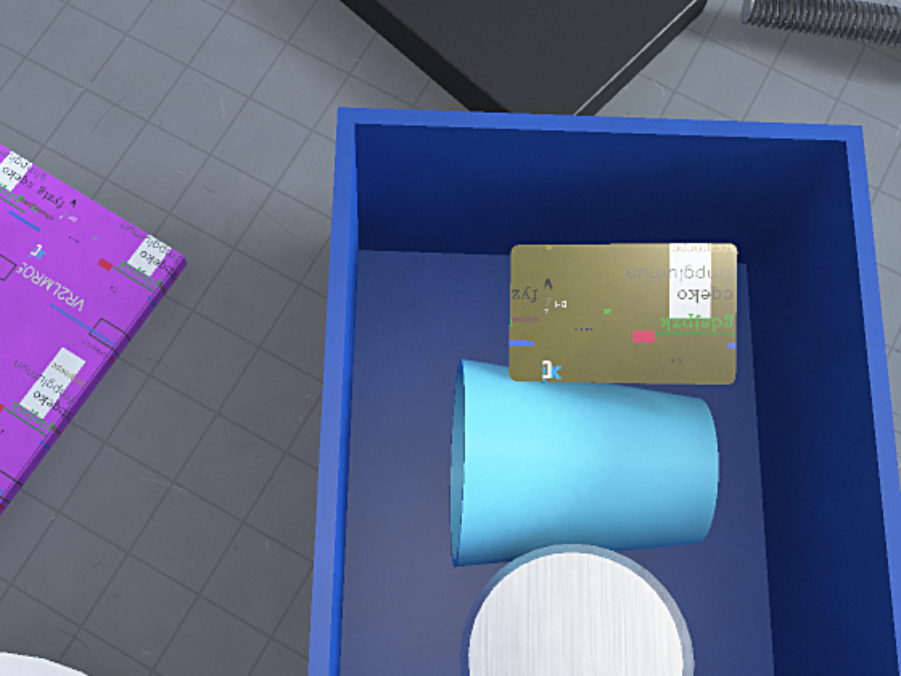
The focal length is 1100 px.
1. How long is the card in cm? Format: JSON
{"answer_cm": 8.5}
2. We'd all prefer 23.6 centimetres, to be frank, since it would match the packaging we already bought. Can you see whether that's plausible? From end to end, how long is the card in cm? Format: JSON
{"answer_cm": 8.5}
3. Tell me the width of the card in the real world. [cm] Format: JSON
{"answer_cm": 5.3}
